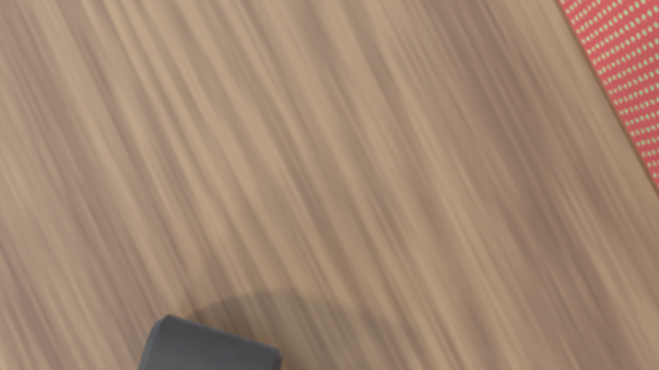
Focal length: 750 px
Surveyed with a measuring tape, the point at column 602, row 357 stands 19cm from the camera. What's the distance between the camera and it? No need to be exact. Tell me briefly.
According to the information above, 19cm.
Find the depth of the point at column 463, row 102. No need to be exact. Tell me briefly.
19cm.
